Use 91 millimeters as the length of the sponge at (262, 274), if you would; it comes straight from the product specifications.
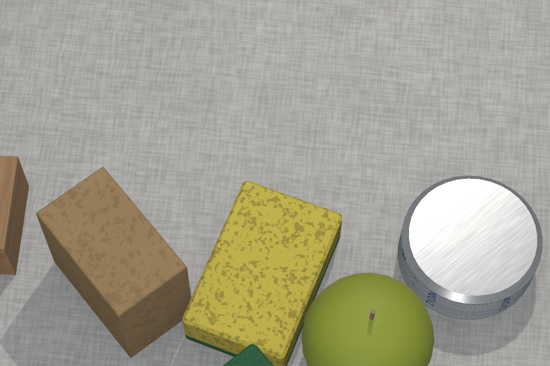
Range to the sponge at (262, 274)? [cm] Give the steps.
Actual size = 9.1 cm (given)
Endpoints: (229, 354), (294, 197)
Apparent size = sqrt((294 - 229)**2 + (354 - 197)**2) = 170 px
Focal length ~ 1380 px
Distance = focal length * actual size / apparent size = 1380 * 9.1 / 170 = 73.9 cm
